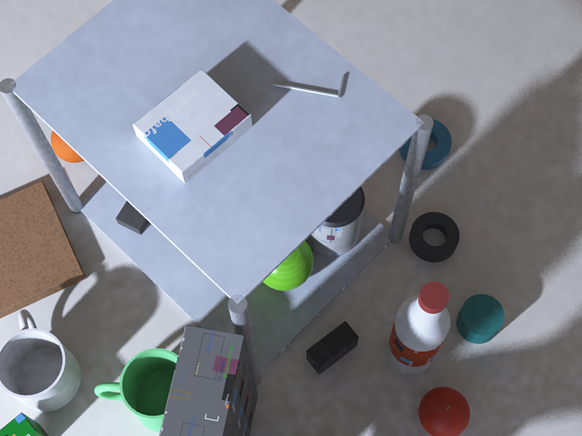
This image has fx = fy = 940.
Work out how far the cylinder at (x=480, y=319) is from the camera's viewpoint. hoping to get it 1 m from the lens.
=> 1.149 m
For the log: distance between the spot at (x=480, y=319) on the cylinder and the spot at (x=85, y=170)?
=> 0.56 m
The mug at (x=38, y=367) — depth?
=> 1.169 m
